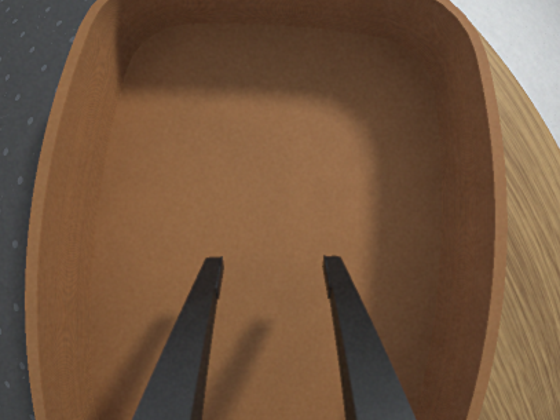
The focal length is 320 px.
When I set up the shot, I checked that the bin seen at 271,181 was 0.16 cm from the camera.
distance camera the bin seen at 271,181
I think there's been a mix-up: it looks like 0.162 metres, not 0.16 cm.

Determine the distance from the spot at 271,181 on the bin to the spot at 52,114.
0.113 metres

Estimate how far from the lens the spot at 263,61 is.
0.169 metres

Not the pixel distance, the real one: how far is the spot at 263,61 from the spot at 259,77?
0.012 metres

